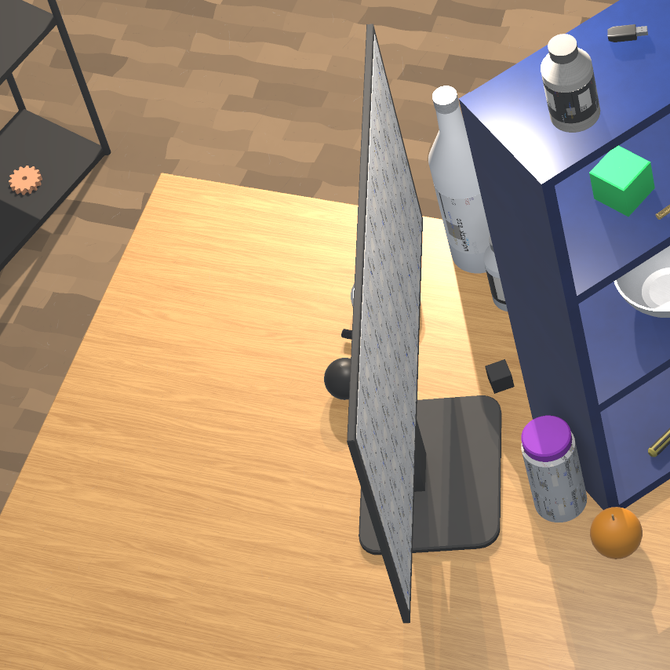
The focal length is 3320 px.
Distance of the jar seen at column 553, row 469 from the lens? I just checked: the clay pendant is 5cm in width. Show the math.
Actual span ≈ 6.2 cm
Endpoints: (527, 475), (579, 462)
Apparent span = √((579 − 527)² + (475 − 462)²) = 54 px
Depth = focal length × actual span ÷ apparent span = 3320 × 6.2 ÷ 54 = 381.2 cm
